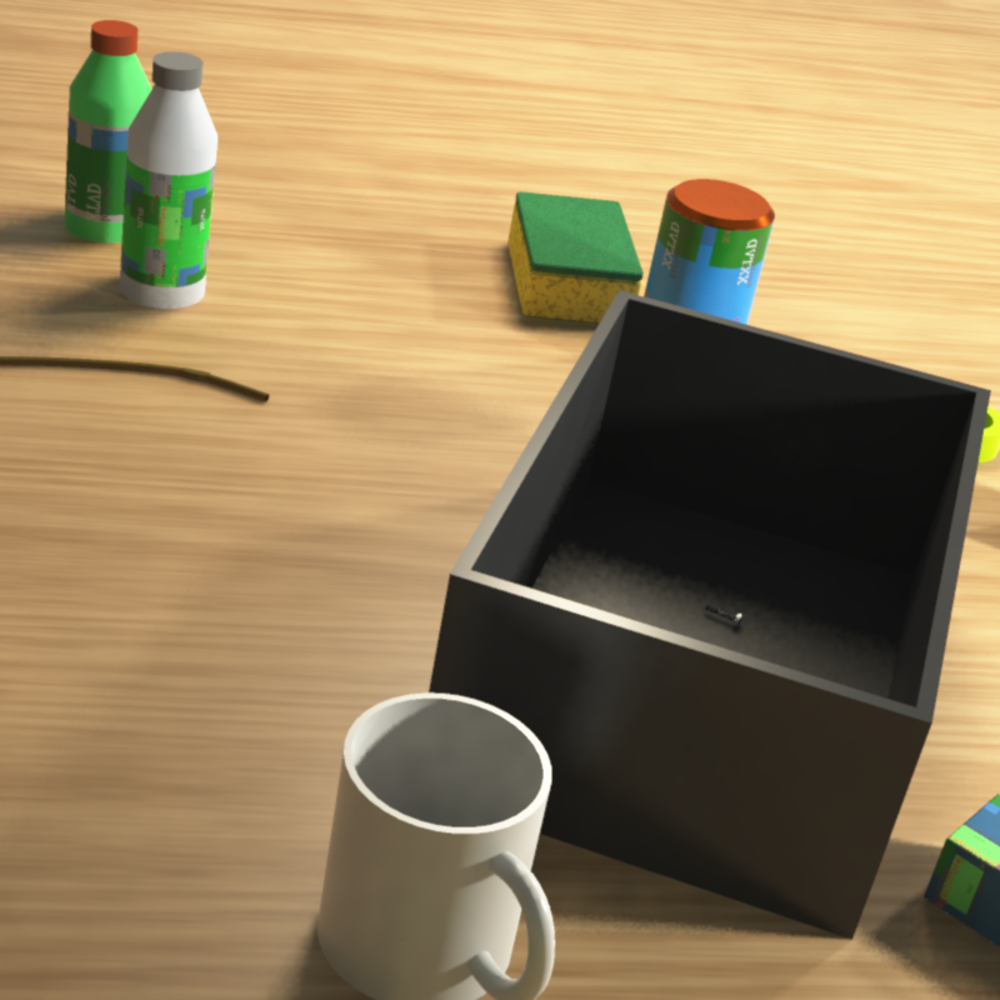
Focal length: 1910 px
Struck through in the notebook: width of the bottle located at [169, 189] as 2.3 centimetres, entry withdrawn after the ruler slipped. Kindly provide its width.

Measured across, the bottle located at [169, 189] comes to 5.3 centimetres.

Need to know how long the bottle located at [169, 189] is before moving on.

The overall length of the bottle located at [169, 189] works out to 16 centimetres.

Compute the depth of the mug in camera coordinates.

Measured from the camera, the mug is 71.1 centimetres away.

